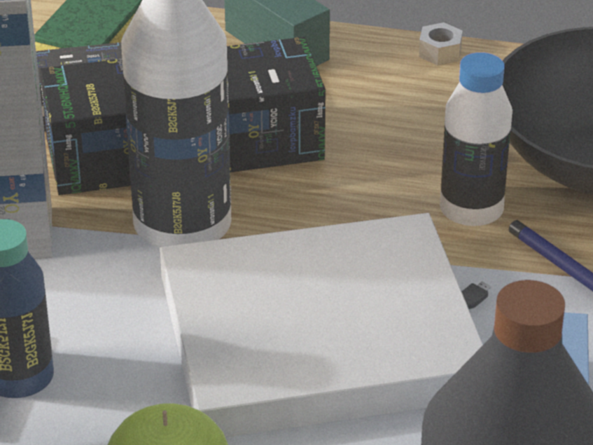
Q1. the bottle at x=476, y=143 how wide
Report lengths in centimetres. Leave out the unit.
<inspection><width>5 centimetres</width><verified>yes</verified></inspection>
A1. 5

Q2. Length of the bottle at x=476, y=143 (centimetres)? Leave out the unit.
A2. 14

